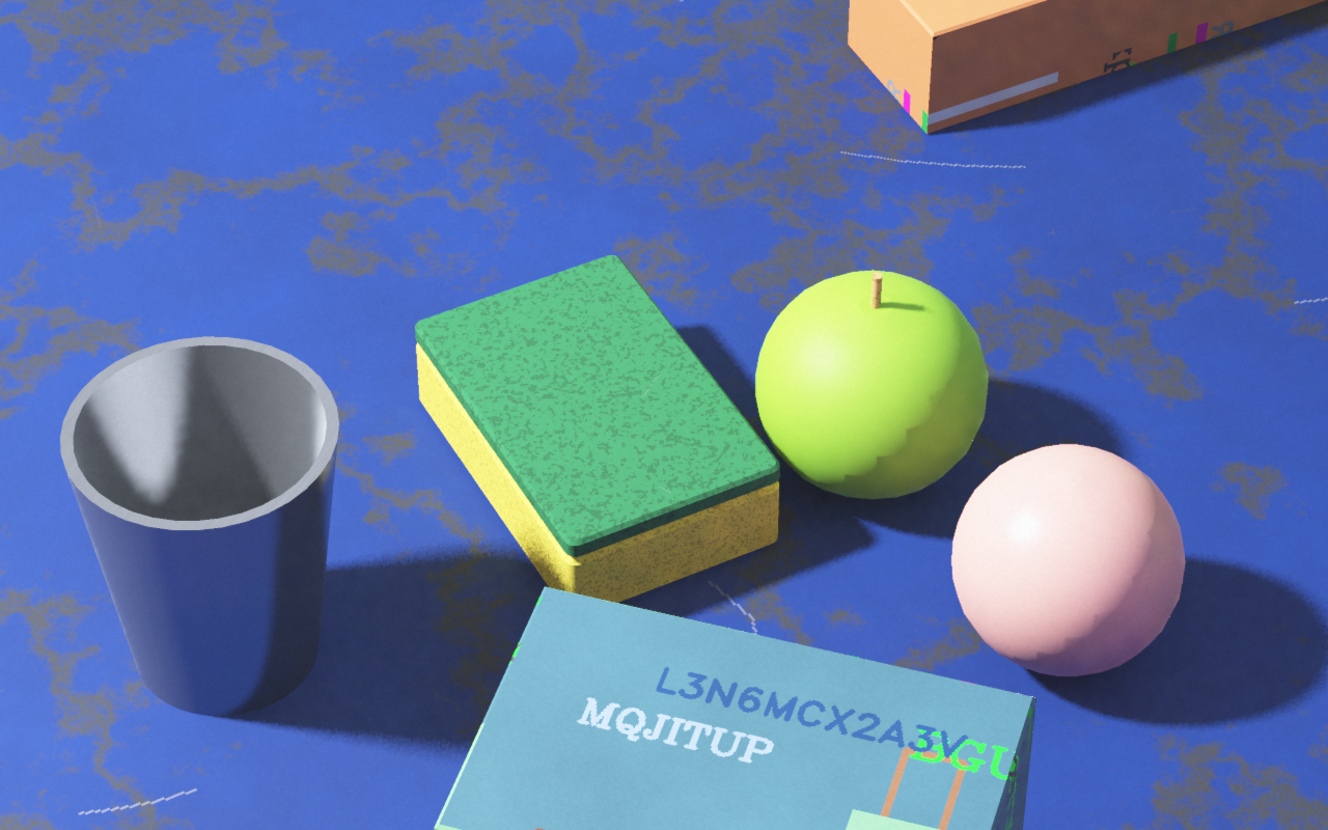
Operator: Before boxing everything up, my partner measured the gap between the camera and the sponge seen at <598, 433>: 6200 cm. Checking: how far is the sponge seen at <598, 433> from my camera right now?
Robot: 6200 cm can't be right. It looks like about 92.3 cm.
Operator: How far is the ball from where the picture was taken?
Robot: Around 86.3 cm
